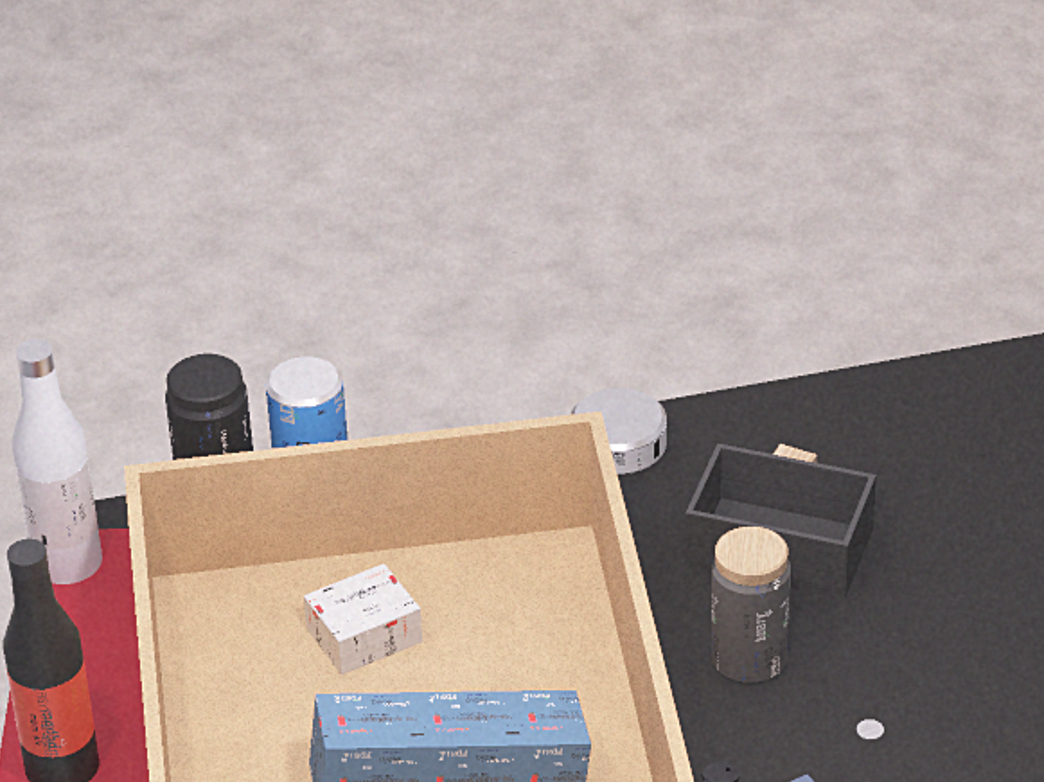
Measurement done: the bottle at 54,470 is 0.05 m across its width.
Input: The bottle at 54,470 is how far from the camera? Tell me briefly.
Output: The camera is 2.45 m from the bottle at 54,470.
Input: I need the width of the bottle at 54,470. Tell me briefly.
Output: 0.05 m
